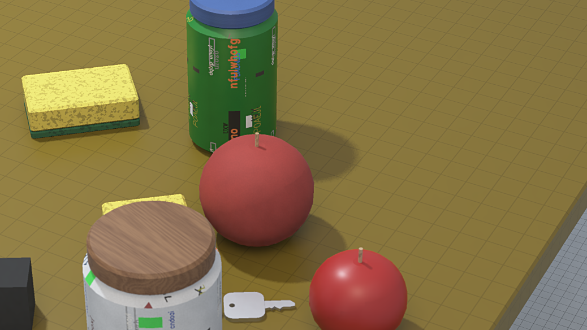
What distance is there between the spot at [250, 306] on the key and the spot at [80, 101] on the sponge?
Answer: ~25.5 centimetres.
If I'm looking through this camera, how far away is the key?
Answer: ~97.6 centimetres.
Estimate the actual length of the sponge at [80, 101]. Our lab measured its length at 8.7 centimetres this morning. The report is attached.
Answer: 8.7 centimetres.
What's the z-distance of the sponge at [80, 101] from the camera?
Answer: ~114.4 centimetres.
